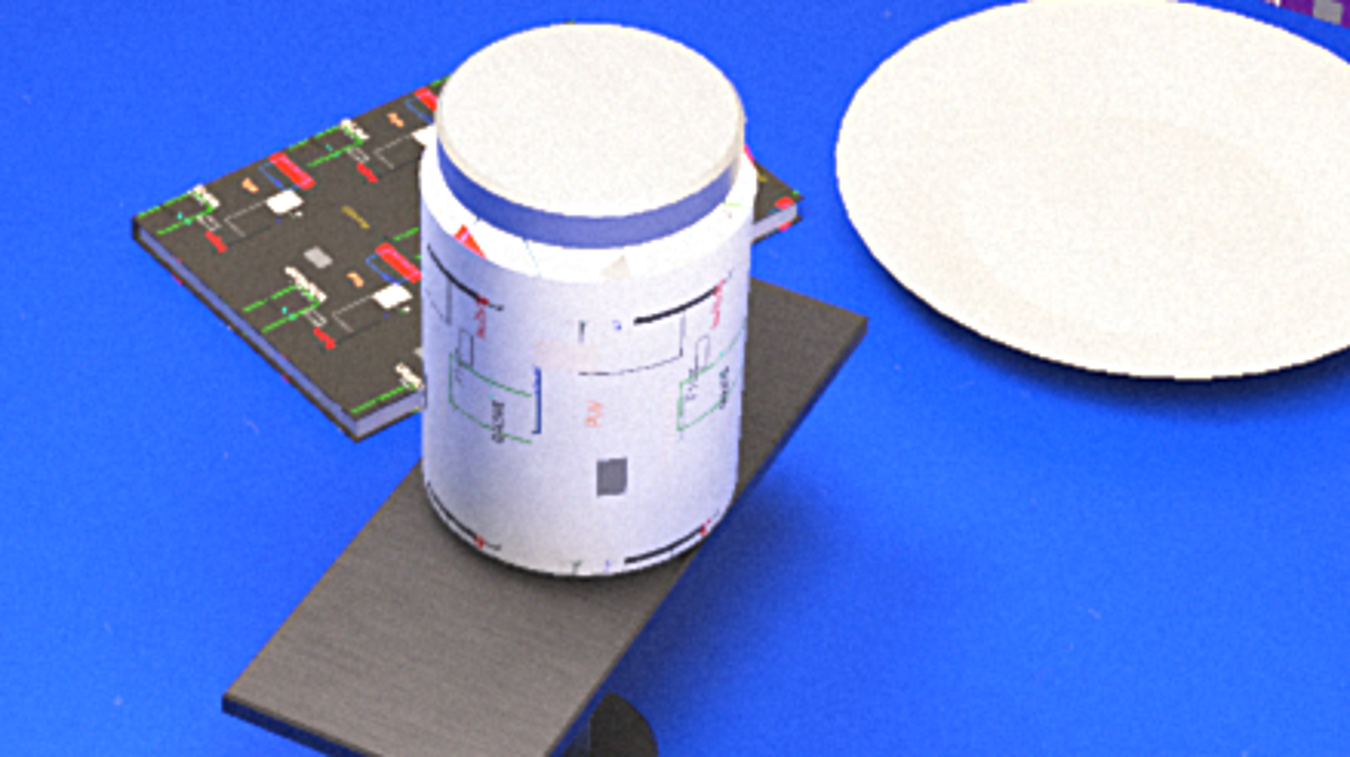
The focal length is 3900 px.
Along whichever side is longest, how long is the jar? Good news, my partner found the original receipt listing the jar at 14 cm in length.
No need to estimate: it's 14 cm.
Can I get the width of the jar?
8 cm
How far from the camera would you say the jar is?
Depth: 94.4 cm.
